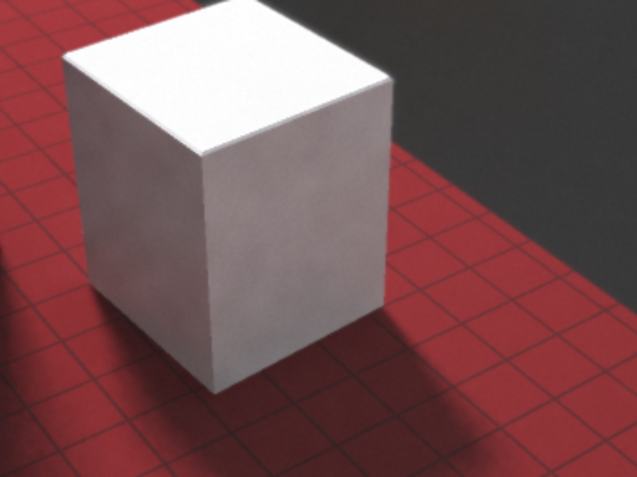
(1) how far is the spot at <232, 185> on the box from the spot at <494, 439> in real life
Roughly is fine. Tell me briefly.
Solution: approx 4in
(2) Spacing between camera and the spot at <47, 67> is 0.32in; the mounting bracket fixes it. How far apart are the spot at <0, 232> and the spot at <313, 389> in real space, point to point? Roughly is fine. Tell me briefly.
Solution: Around 5in, point to point.
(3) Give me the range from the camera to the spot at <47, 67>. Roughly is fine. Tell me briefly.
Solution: About 20in, going by the photo. Is 0.32in a typo?
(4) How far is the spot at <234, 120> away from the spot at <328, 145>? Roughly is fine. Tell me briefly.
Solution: The distance is about 1in.
